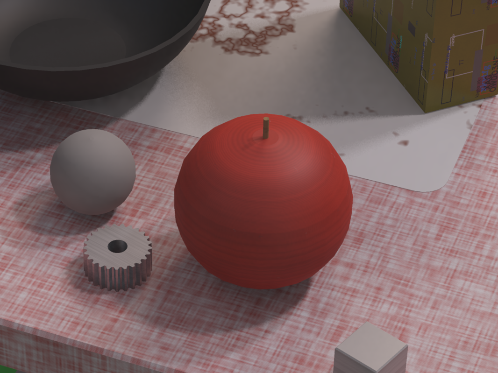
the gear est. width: 0.03 metres
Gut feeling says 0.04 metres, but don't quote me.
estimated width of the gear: 0.03 metres
